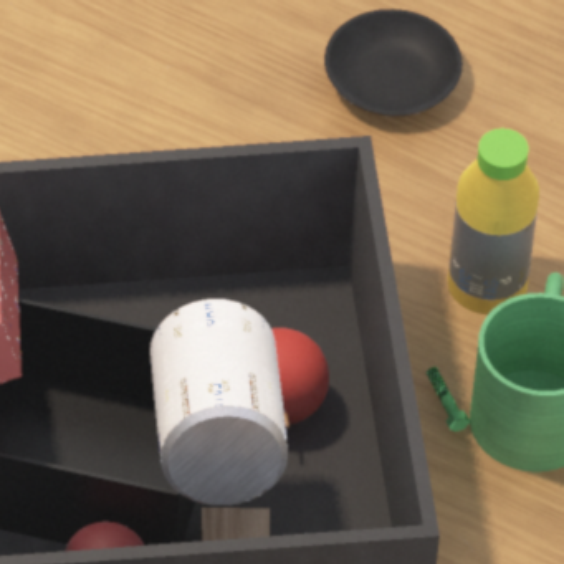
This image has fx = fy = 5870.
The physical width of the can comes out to 0.07m.
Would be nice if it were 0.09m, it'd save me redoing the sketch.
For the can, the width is 0.07m.
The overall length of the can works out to 0.13m.
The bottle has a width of 0.05m.
